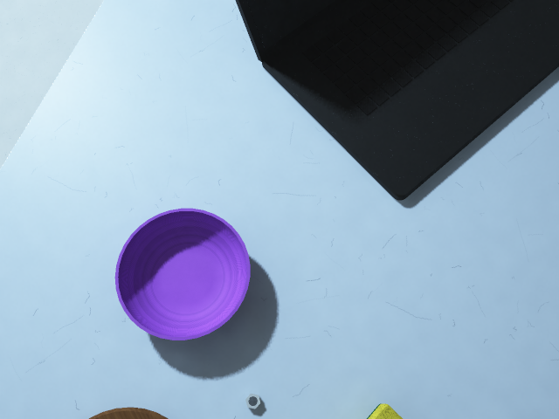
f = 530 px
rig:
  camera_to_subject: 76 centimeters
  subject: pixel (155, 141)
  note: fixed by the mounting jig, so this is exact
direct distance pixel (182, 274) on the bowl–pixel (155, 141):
20 centimeters.
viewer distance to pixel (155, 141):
76 centimeters.
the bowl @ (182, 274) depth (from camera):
69 centimeters.
